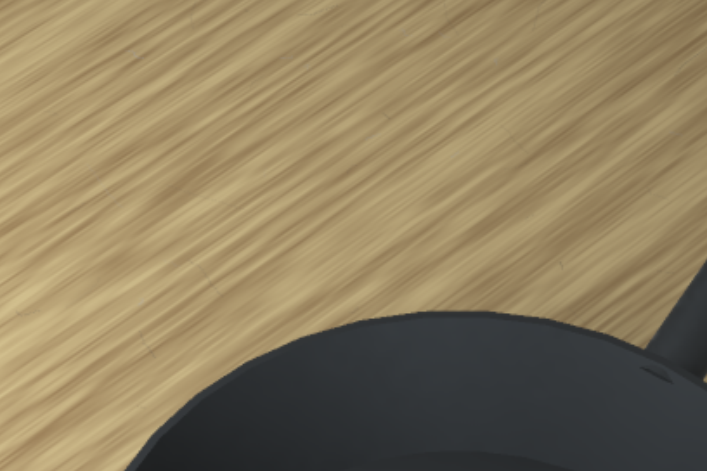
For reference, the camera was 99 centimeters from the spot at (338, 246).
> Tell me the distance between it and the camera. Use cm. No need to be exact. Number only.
99
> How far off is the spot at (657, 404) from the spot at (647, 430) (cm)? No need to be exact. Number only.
1
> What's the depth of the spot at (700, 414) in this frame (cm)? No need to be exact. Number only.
90
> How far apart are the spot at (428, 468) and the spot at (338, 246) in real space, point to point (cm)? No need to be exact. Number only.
9
